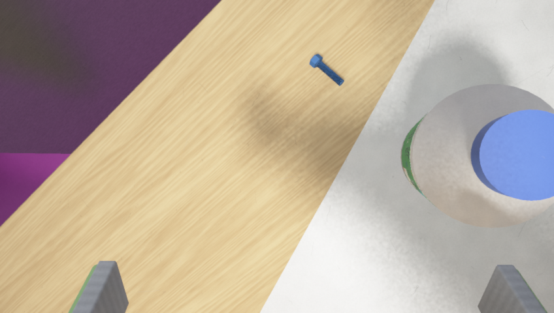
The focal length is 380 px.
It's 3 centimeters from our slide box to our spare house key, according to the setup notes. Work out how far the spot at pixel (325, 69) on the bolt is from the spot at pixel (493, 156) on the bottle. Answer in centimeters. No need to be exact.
19 centimeters
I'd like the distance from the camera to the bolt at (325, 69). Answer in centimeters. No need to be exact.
30 centimeters
